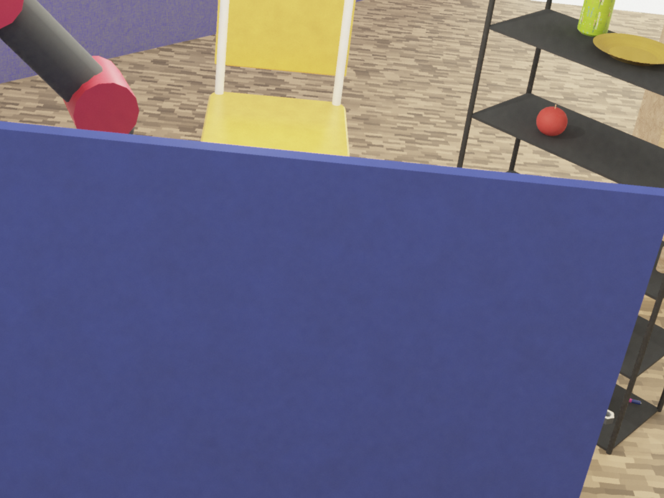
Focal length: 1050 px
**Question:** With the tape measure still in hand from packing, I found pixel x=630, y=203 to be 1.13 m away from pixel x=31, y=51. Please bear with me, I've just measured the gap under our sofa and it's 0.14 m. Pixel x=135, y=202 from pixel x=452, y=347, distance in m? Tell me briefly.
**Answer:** Straight line: 0.54 m.

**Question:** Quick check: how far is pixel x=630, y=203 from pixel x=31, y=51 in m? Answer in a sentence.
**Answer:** You said it's 1.13 m.

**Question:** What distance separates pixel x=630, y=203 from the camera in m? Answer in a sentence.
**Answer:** It's 1.5 m away.

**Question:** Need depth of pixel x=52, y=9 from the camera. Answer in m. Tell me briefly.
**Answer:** 5.47 m.

